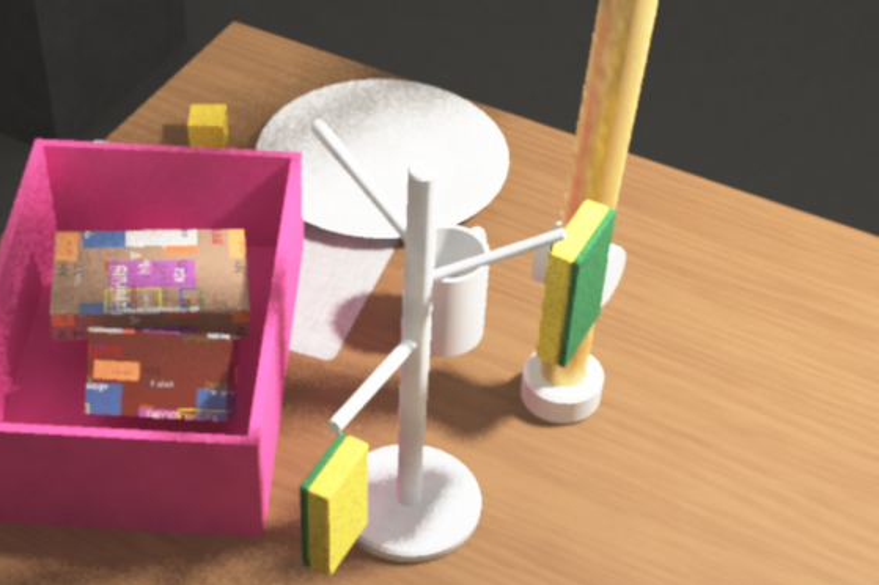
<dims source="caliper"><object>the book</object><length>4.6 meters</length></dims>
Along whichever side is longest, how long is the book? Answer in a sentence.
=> I think there's been a mix-up: it looks like 0.176 meters, not 4.6 meters.
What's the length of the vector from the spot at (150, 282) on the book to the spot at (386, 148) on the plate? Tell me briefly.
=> Estimated: 0.388 meters.
